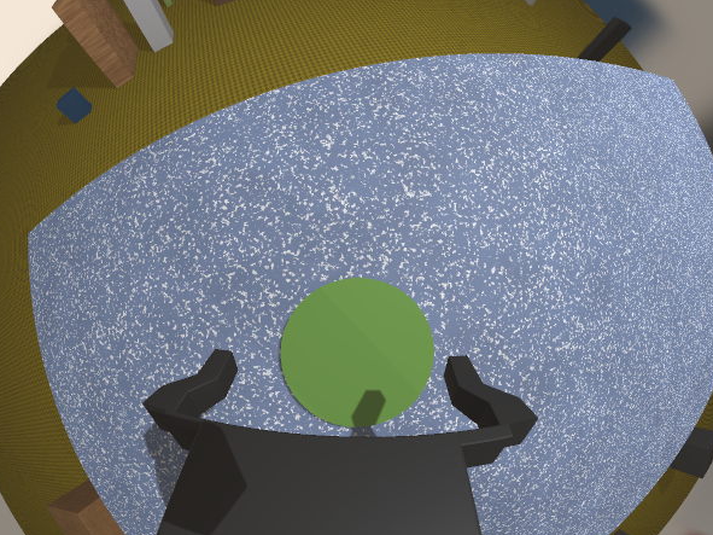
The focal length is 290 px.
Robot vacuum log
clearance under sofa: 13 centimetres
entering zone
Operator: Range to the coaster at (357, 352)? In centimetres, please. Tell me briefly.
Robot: In camera coordinates, the coaster at (357, 352) has a depth of 18.1 centimetres.
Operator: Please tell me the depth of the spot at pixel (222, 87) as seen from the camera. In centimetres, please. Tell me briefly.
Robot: The range from the camera to the spot at pixel (222, 87) is 120.7 centimetres.
